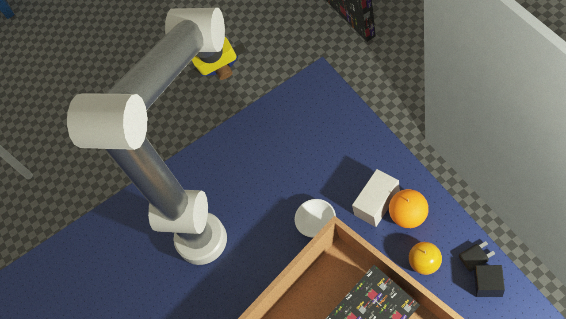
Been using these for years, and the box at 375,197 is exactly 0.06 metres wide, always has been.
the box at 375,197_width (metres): 0.06
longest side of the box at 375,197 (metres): 0.1
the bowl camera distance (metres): 1.37
